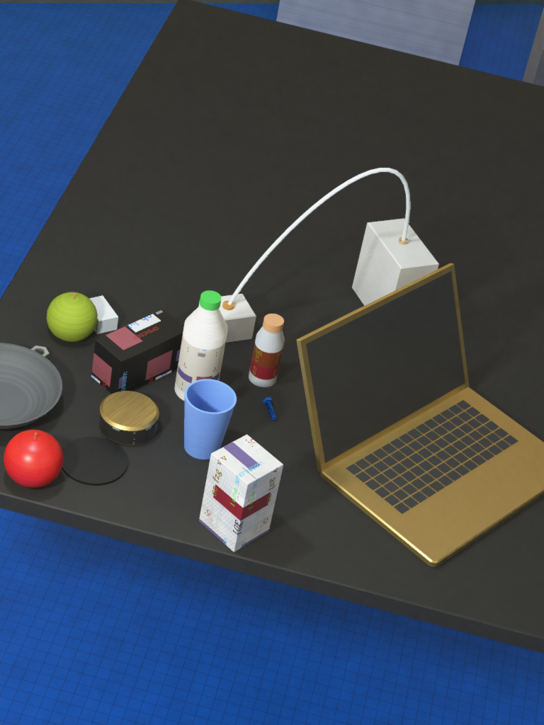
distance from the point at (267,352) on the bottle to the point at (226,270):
0.3 m
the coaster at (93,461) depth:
2.2 m
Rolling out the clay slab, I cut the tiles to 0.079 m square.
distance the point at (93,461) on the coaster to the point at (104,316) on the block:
0.3 m
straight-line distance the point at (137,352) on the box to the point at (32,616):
1 m
